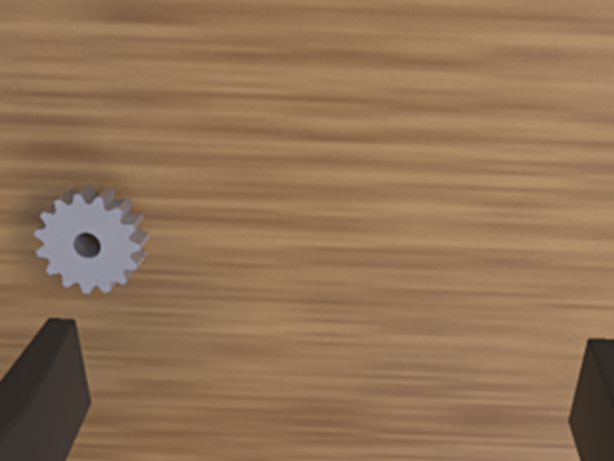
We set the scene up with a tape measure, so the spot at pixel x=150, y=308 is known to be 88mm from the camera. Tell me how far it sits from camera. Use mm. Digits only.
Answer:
88
